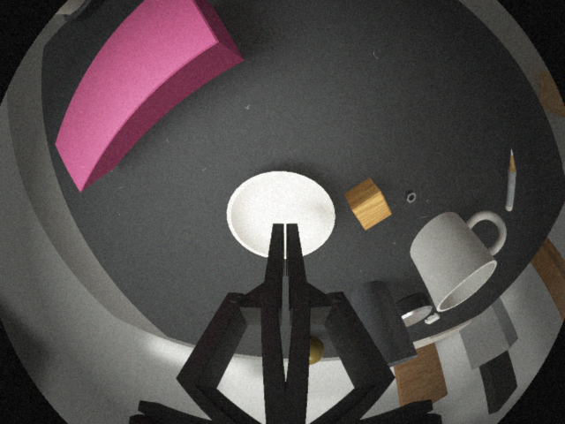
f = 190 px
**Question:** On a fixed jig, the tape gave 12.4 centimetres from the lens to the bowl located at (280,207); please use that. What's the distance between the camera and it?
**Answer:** 12.4 centimetres

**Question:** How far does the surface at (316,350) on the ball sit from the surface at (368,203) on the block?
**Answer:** 26.2 centimetres

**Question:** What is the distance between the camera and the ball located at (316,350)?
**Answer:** 23.8 centimetres

